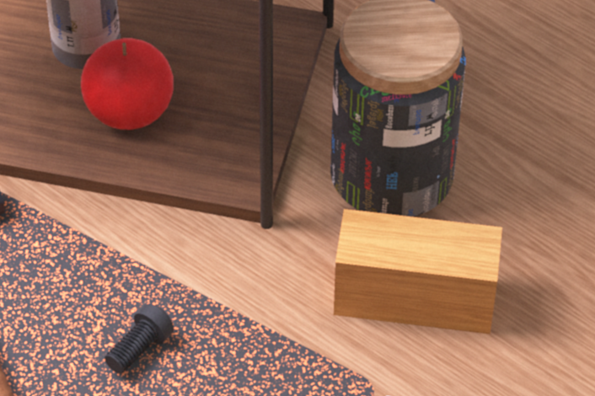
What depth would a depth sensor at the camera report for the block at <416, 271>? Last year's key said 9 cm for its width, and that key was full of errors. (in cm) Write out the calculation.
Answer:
Physical size ≈ 6.8 cm
Opposite edges: (410, 323), (422, 218)
Size in pixels = √((422 - 410)² + (323 - 218)²) = 106 px
Focal length ≈ 1990 px
Depth = focal length × physical size / size in pixels = 1990 × 6.8 / 106 = 127.7 cm
